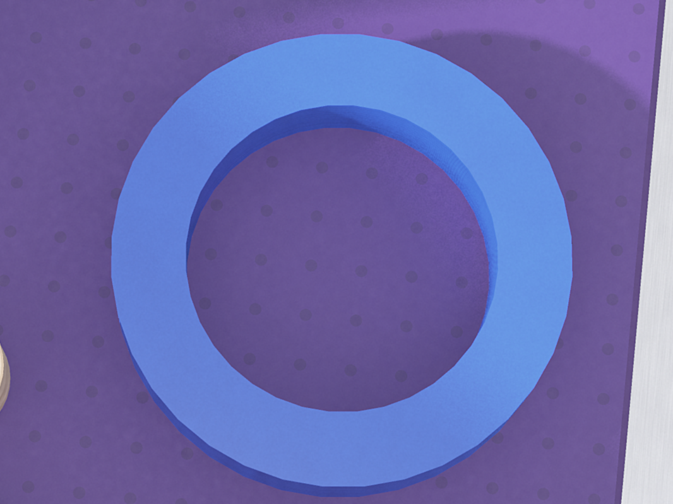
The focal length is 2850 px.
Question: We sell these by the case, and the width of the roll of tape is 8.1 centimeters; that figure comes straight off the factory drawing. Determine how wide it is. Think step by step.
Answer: Actual size ~ 8.1 cm (as stated)
There's nothing to calculate: the width is 8.1 cm.
